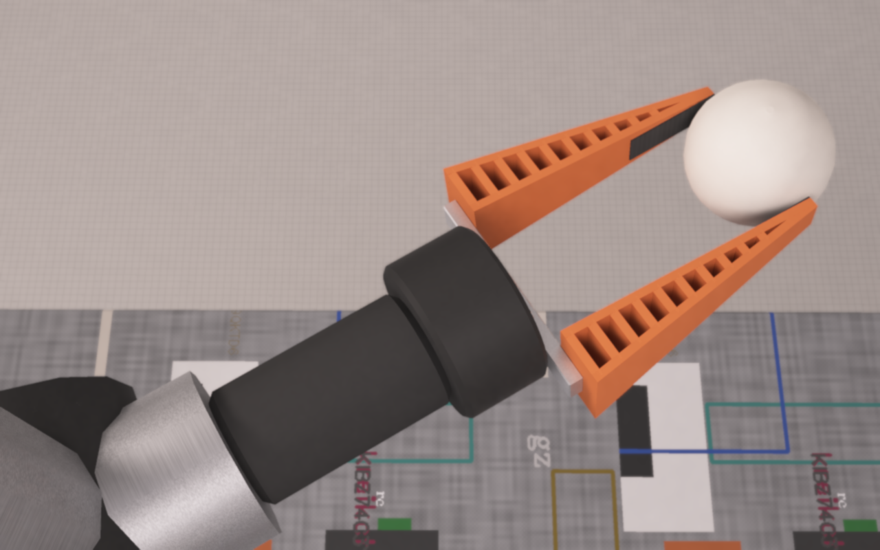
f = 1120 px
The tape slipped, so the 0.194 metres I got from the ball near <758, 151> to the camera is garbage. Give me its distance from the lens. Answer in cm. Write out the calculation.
True size ≈ 5.5 cm
Endpoints: (688, 179), (828, 120)
Apparent size = sqrt((828 - 688)^2 + (179 - 120)^2) = 152 px
Distance = focal length * true size / apparent size = 1120 * 5.5 / 152 = 40.5 cm
